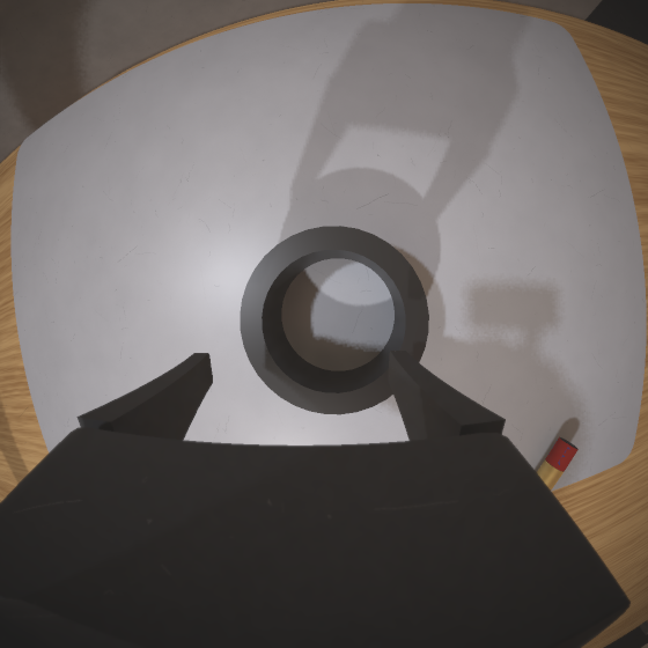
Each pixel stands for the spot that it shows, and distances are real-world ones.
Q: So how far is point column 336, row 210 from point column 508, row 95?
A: Close to 6.9 inches.
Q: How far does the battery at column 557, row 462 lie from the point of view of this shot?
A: I'd estimate 7.6 inches.
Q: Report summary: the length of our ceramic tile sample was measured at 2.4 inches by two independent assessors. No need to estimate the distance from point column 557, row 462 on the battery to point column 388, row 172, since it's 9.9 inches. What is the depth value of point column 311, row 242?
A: The camera is 6.4 inches from point column 311, row 242.
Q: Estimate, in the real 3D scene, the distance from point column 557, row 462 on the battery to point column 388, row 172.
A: The answer is 9.9 inches.
